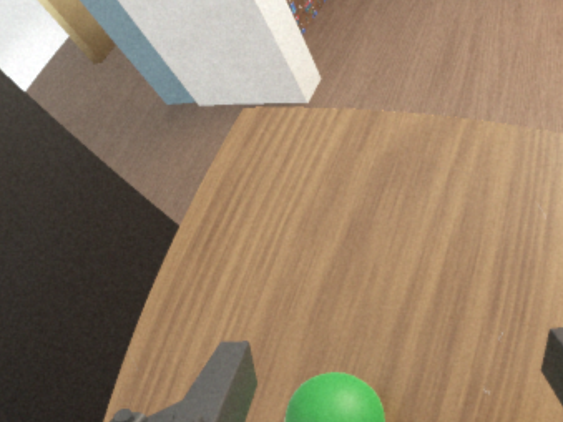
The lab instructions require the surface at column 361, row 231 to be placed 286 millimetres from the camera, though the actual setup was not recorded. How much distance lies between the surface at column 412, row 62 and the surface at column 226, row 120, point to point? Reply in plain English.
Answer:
Measured point to point, the surface at column 412, row 62 and the surface at column 226, row 120 are 810 millimetres apart.
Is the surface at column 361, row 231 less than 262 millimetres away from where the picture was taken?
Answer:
Yes
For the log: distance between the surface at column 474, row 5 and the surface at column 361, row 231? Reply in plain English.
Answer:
The 3D distance between the surface at column 474, row 5 and the surface at column 361, row 231 comes to 1861 millimetres.
